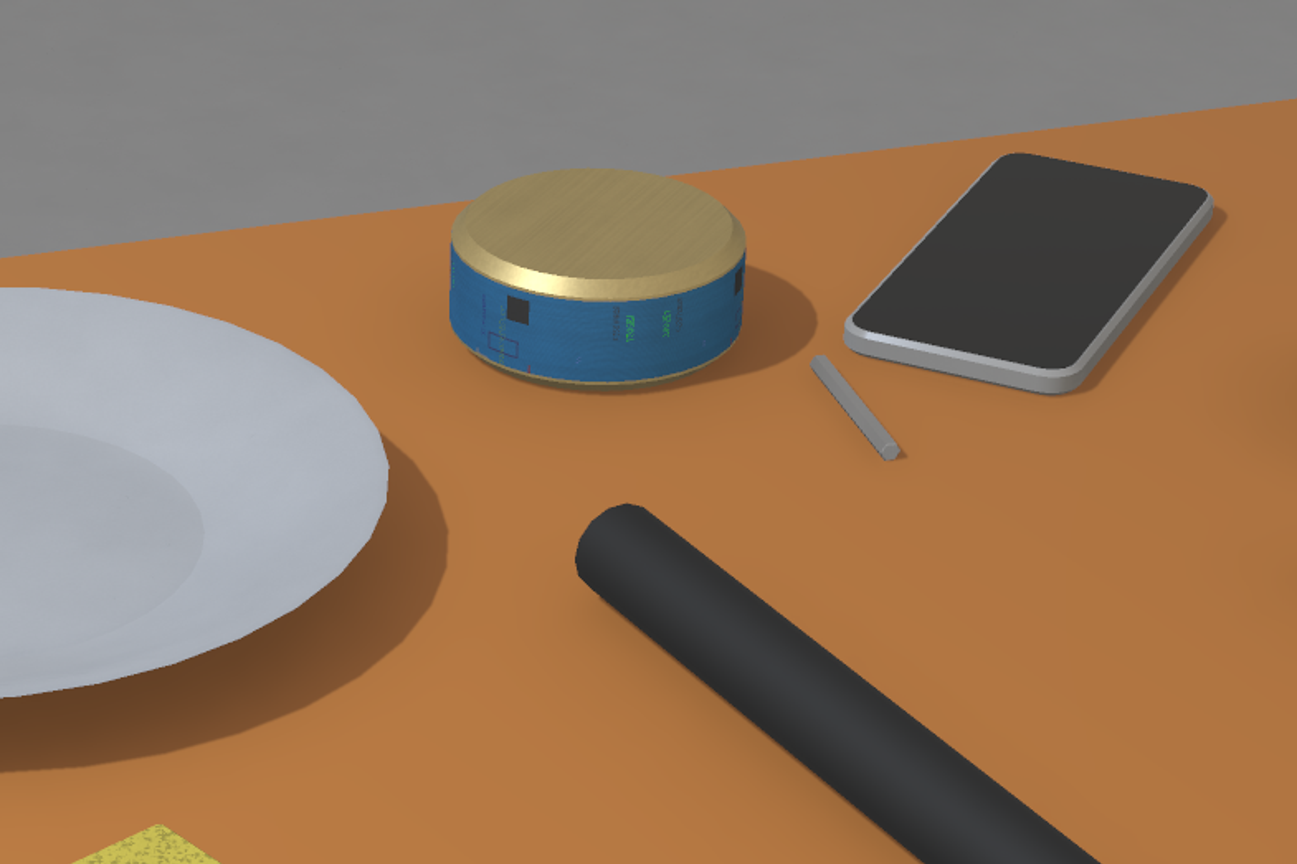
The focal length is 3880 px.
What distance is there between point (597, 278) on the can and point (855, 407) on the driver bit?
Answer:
Roughly 0.08 m.
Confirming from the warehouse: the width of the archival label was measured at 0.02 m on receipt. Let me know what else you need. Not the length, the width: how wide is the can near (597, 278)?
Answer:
0.08 m or so.
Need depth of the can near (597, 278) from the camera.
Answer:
The can near (597, 278) sits about 1.08 m away.
